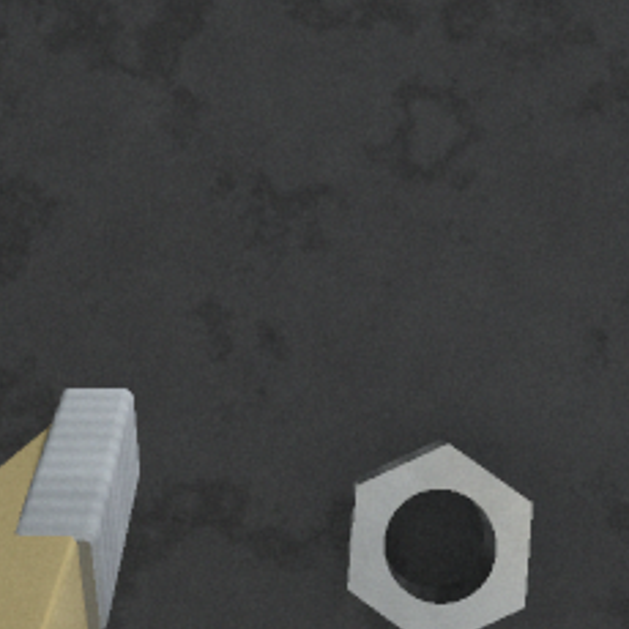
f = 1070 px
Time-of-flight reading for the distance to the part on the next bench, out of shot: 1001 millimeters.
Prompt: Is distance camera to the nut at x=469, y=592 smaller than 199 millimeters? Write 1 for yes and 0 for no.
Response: 0

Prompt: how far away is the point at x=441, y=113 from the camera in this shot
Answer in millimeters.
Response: 261 millimeters

